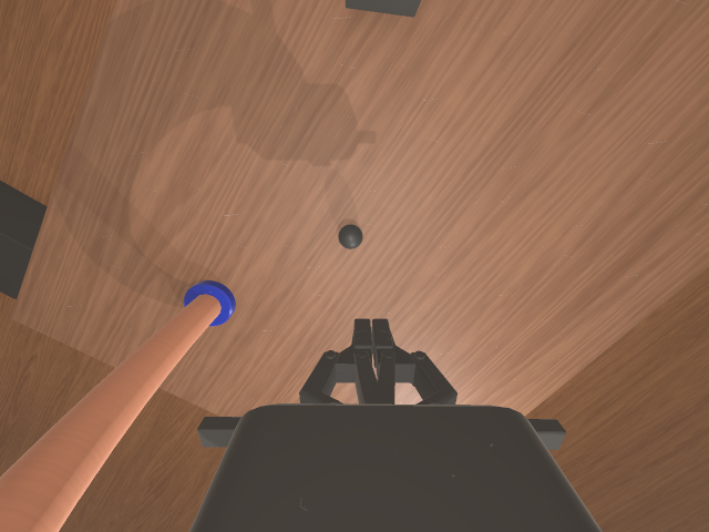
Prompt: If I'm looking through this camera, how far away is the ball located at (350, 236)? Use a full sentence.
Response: Measured from the camera, the ball located at (350, 236) is 43.2 centimetres away.

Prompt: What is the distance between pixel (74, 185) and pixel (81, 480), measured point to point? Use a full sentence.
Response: The vector from pixel (74, 185) to pixel (81, 480) has a length of 46.4 centimetres.

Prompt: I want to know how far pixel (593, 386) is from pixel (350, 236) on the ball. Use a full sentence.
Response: The vector from pixel (350, 236) on the ball to pixel (593, 386) has a length of 194.2 centimetres.

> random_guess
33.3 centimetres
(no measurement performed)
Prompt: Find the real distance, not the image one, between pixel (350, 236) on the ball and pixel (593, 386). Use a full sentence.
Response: The Euclidean distance from pixel (350, 236) on the ball to pixel (593, 386) measures 194.2 centimetres.

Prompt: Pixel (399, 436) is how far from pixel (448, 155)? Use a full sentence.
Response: The Euclidean distance from pixel (448, 155) to pixel (399, 436) measures 44.7 centimetres.

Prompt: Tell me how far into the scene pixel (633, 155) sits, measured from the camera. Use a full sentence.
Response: The distance from the camera to pixel (633, 155) is 43.6 centimetres.

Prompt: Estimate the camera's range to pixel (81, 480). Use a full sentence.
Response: Pixel (81, 480) has a depth from the camera of 19.6 centimetres.

